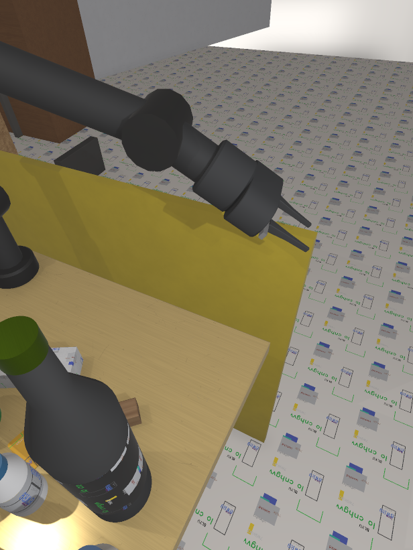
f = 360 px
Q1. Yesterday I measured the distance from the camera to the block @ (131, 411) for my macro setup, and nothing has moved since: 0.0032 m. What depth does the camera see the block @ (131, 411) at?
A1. That 0.0032 m doesn't fit this picture. I'd estimate 0.45 m.

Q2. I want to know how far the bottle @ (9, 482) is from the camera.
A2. around 0.34 m

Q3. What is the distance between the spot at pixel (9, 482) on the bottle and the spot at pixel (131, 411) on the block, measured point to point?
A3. around 0.15 m

